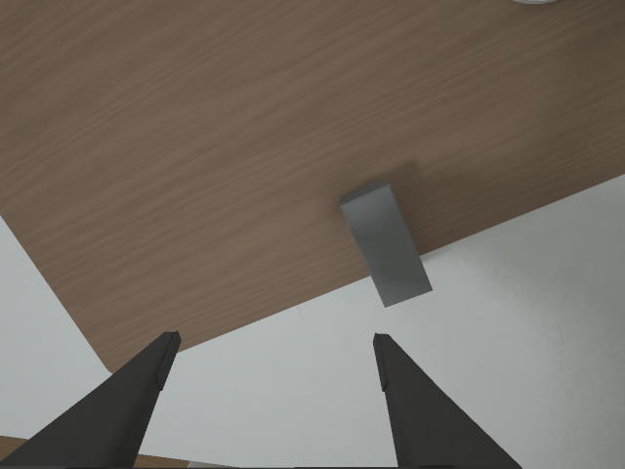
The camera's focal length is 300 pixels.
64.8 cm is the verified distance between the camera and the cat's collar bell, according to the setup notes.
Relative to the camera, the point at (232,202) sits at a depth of 24.6 cm.
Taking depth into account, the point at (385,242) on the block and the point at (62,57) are 27.7 cm apart.
